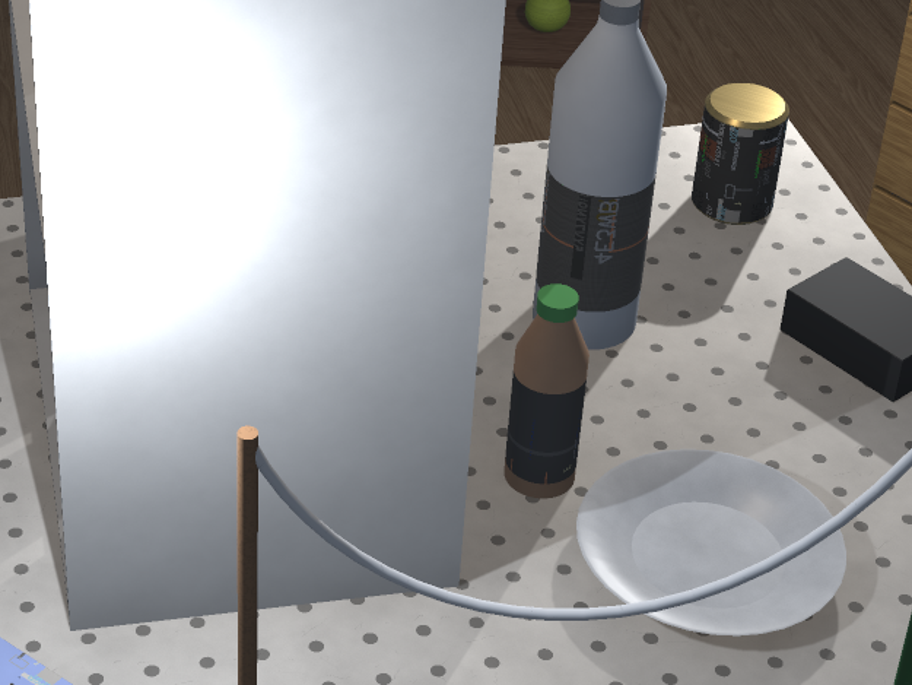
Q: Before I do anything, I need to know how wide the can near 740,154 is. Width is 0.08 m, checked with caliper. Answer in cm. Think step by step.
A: Real span ≈ 8.0 cm, as given
Answer: 8.0 cm
